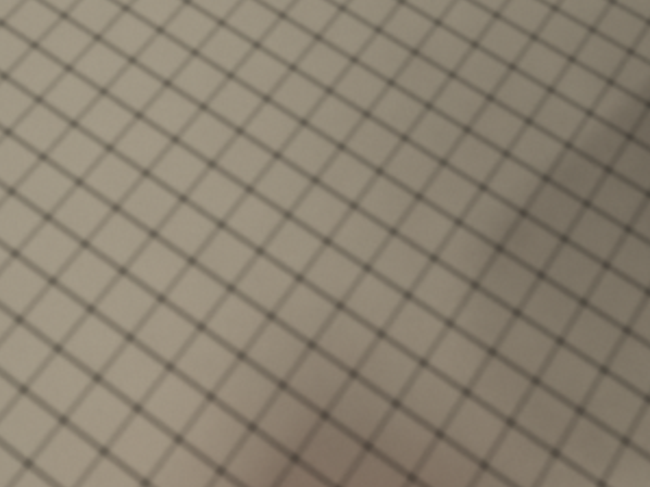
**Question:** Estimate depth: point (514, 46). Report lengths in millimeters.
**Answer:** 267 mm.

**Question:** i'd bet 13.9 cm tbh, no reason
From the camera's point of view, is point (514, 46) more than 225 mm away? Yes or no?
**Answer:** Yes.

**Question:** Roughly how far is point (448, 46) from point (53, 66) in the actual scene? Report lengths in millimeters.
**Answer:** 105 mm.

